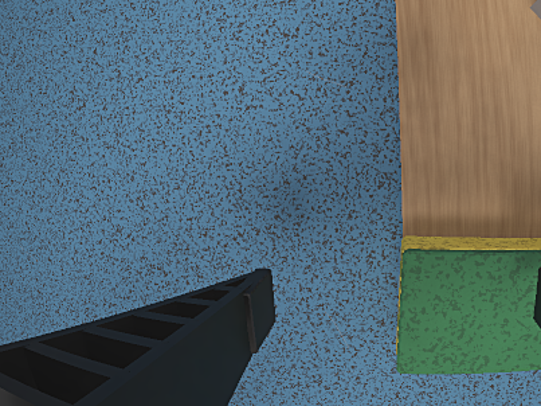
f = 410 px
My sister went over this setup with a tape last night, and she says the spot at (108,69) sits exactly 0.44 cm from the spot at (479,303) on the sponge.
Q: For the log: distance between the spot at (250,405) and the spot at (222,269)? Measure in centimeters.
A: roughly 8.9 cm
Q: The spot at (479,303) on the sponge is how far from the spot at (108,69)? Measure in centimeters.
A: It looks closer to 23.9 cm, so I'd double-check that 0.44 cm.
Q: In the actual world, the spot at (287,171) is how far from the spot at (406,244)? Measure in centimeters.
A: roughly 6.9 cm
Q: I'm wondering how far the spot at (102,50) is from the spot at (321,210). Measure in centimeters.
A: roughly 16.6 cm
